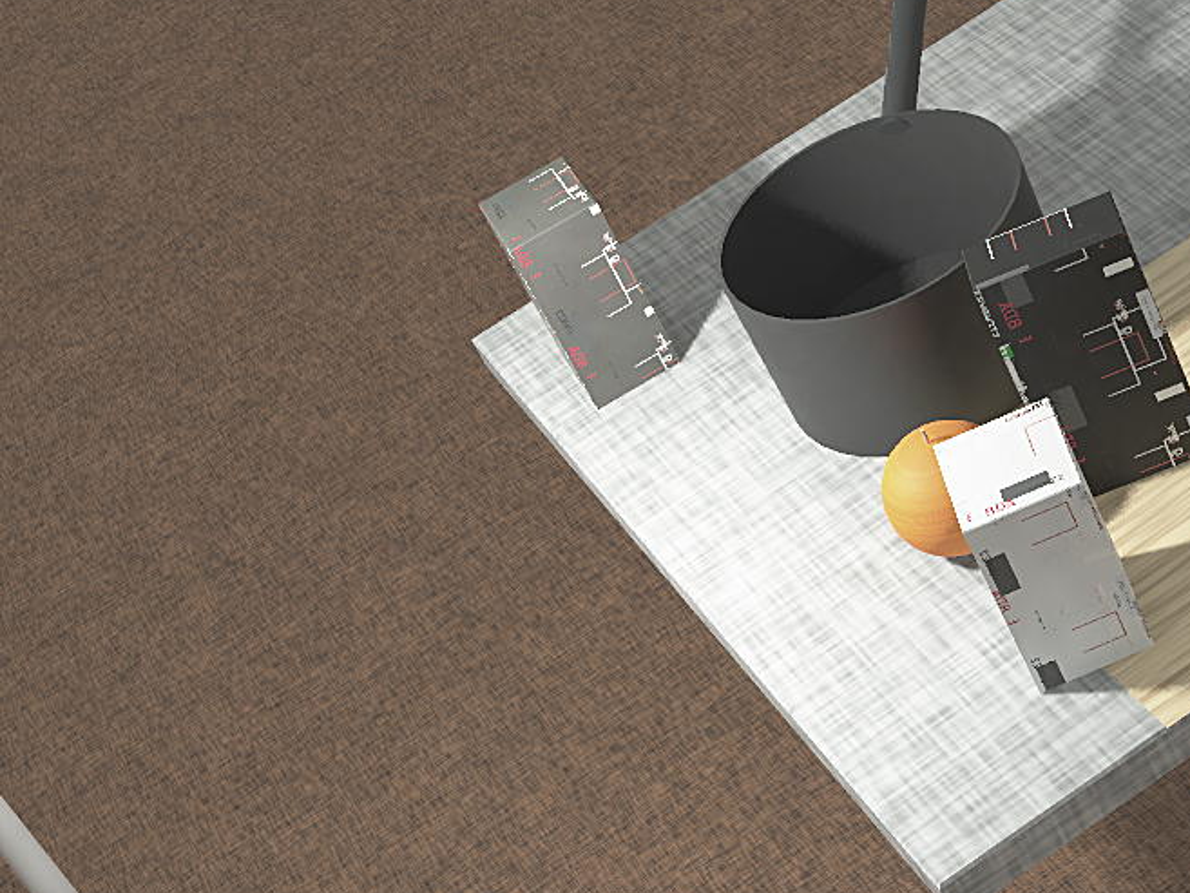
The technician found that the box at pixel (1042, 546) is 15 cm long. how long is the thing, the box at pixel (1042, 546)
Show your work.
Physical span: about 15.0 cm (your figure)
There's nothing to calculate: the length is 15.0 cm.
